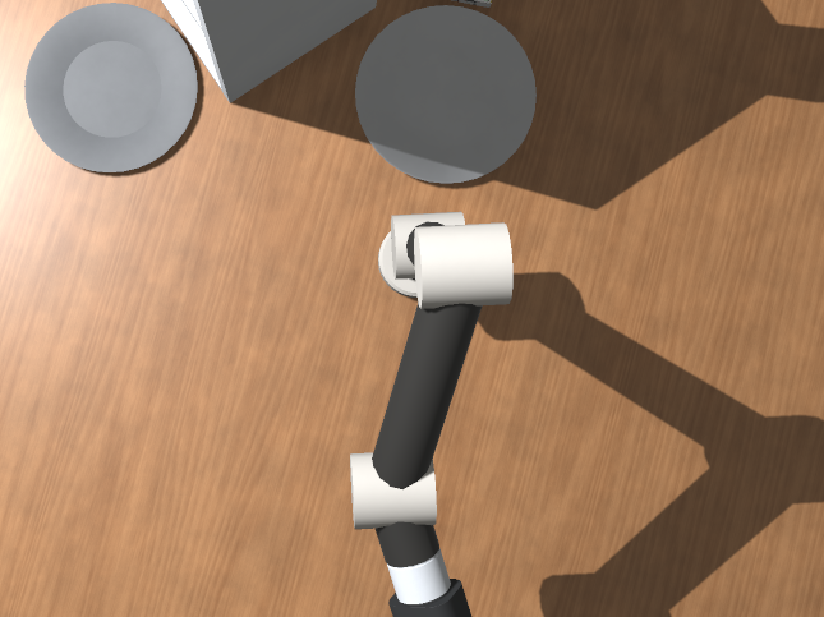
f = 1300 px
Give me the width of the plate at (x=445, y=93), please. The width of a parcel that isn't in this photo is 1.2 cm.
Close to 23 cm.
